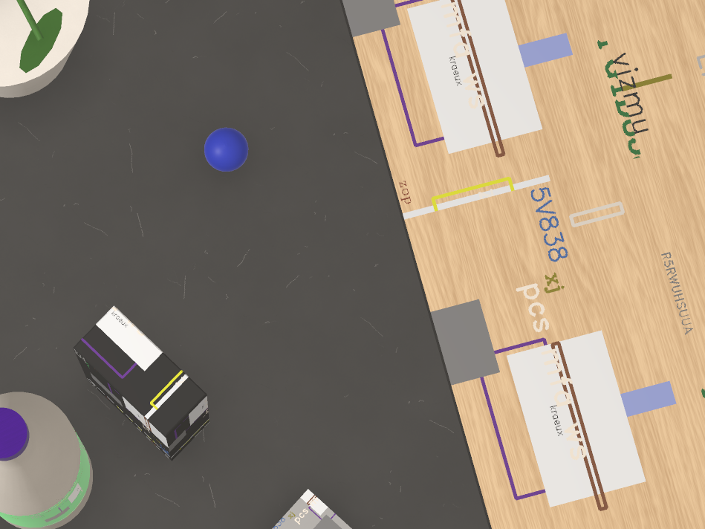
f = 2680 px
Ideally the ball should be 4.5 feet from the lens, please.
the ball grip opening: 0.1 feet
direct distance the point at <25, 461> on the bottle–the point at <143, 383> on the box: 0.4 feet
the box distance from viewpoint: 5.6 feet
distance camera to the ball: 6.2 feet
